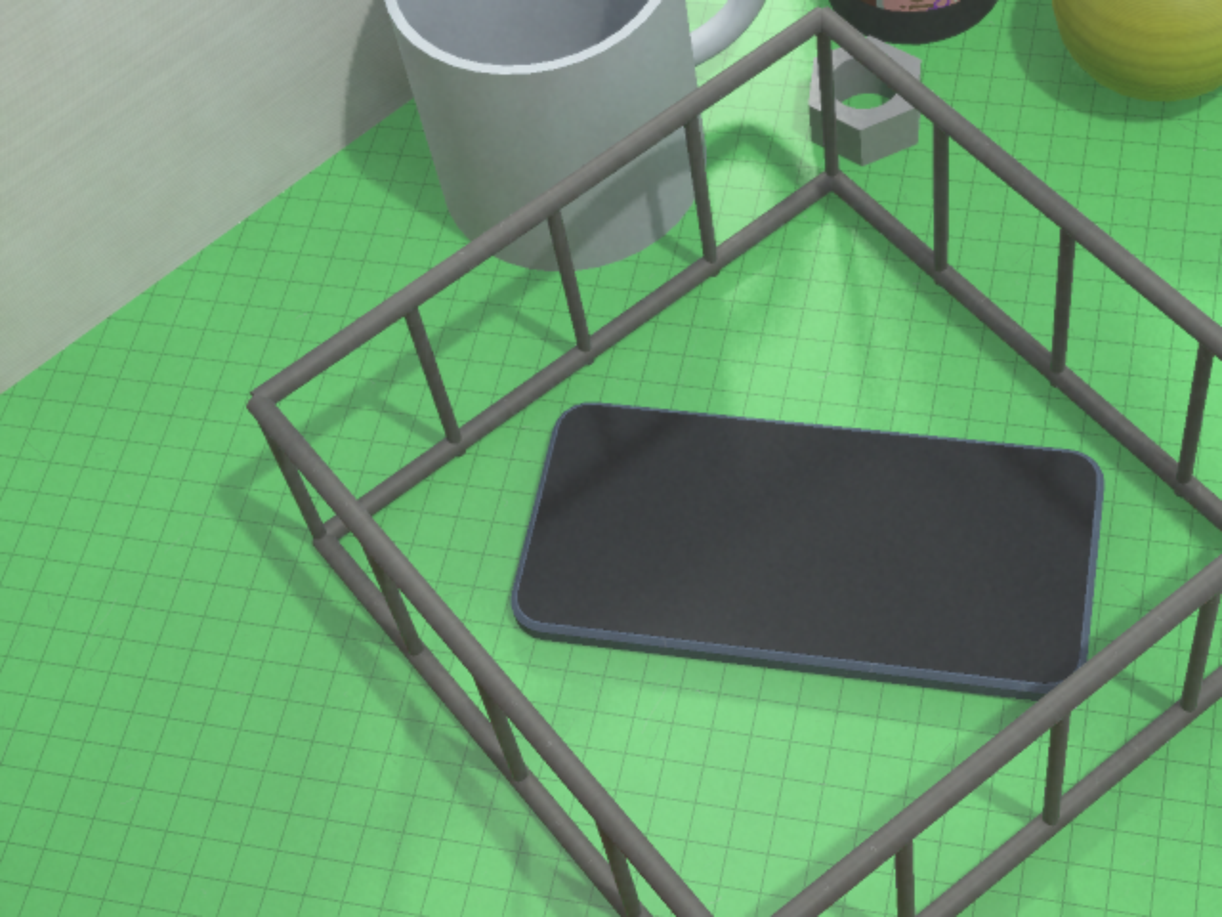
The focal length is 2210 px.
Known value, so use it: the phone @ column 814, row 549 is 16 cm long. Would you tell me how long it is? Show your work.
Physical size = 16.0 cm (your figure)
Answer: 16.0 cm
